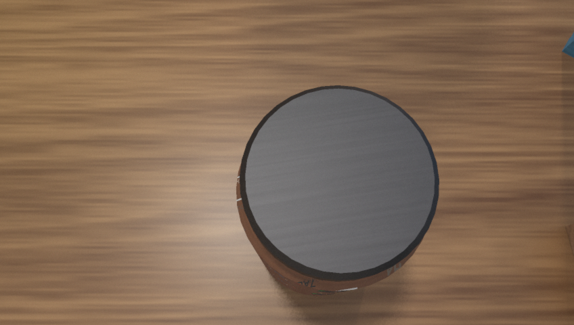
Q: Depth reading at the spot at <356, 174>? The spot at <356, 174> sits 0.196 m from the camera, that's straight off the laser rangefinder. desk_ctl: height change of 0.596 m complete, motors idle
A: 0.196 m
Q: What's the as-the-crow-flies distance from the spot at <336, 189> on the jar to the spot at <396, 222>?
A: 0.024 m
